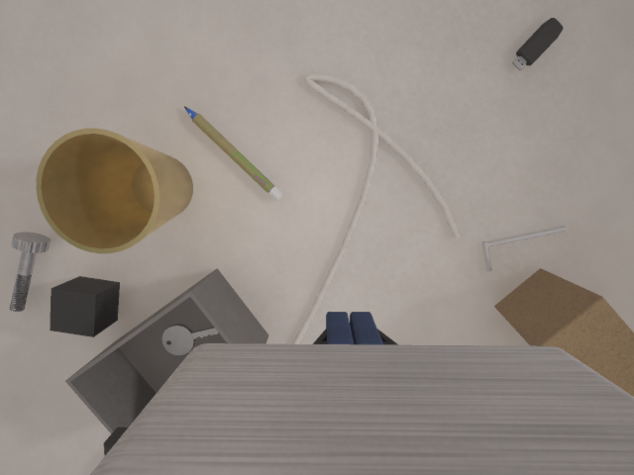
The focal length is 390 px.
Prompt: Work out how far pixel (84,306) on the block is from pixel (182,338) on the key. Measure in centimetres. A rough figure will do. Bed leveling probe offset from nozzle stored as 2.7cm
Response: 8cm

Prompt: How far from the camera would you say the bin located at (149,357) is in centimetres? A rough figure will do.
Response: 33cm

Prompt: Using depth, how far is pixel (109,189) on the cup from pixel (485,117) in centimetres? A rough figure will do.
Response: 28cm

